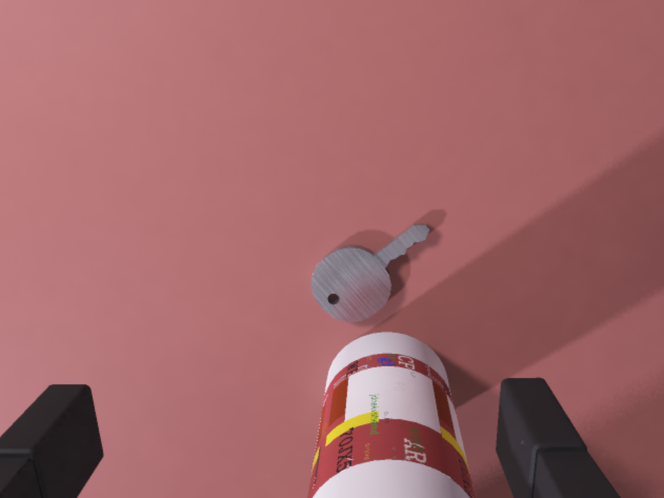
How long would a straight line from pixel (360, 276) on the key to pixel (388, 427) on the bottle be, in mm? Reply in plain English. The direct distance between pixel (360, 276) on the key and pixel (388, 427) on the bottle works out to 55 millimetres.
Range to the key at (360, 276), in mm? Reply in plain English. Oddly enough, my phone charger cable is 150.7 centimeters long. Measured from the camera, the key at (360, 276) is 178 millimetres away.
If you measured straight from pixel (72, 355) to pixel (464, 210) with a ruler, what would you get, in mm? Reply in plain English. Pixel (72, 355) and pixel (464, 210) are 149 millimetres apart.
